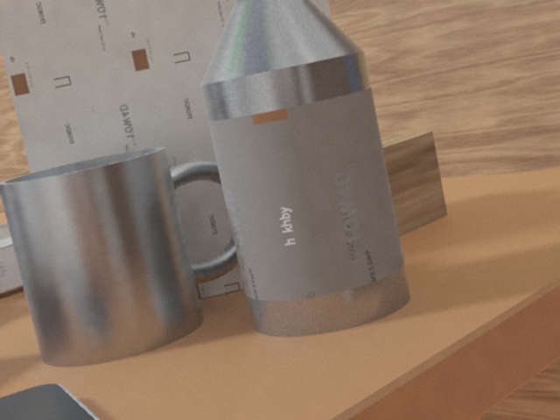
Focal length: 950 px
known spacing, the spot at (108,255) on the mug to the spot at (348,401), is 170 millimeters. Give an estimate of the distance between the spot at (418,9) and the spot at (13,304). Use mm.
roughly 631 millimeters

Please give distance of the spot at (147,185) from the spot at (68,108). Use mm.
roughly 100 millimeters

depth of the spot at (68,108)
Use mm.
roughly 558 millimeters

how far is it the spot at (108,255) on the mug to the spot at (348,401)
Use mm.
170 millimeters

